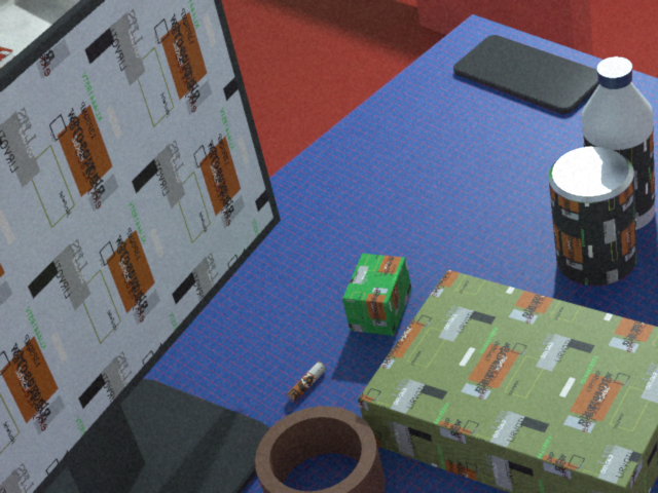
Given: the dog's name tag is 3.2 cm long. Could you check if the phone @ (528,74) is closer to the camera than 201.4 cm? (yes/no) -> Yes
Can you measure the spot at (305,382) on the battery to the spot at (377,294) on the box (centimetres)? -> 10.2
